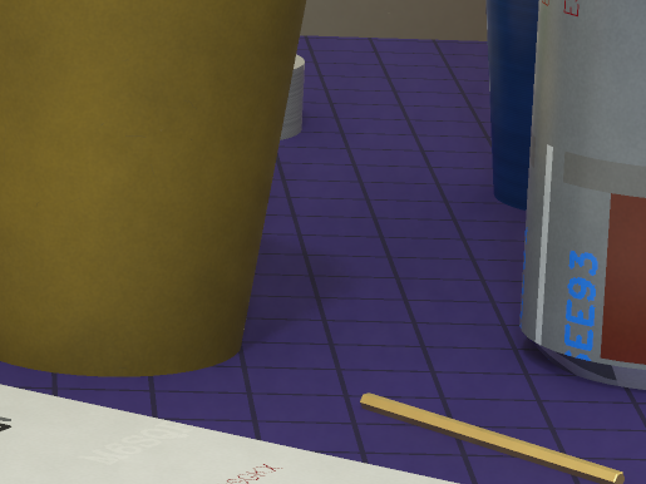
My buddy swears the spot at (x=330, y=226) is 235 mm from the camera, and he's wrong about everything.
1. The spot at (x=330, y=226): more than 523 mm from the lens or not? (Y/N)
Y.
